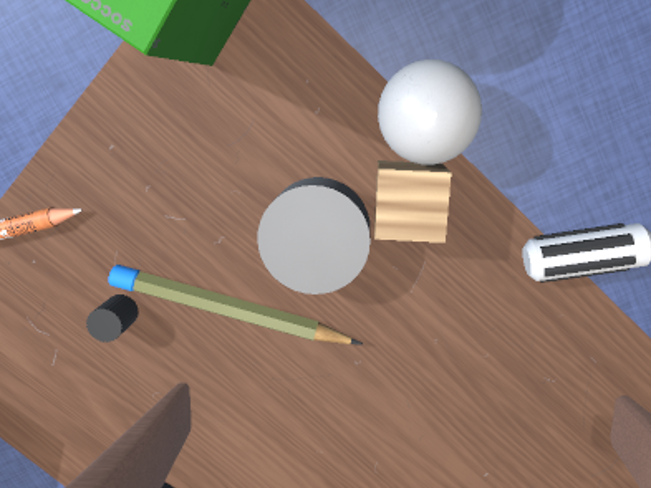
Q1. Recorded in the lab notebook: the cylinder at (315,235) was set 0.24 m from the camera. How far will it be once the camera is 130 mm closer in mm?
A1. 110 mm.

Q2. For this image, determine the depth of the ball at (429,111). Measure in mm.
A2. 204 mm.

